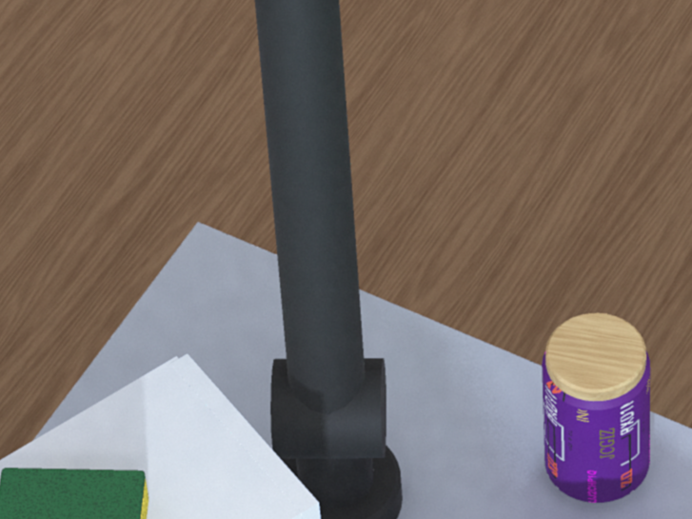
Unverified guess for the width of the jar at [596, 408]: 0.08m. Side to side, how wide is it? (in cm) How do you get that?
Distance from the camera ≈ 311.5 cm
Opposite edges: (543, 408), (649, 408)
Span in the image = 649 − 543 = 106 px
Focal length ≈ 3940 px
Actual span = distance from the camera × span in the image / focal length = 311.5 × 106 / 3940 = 8.4 cm
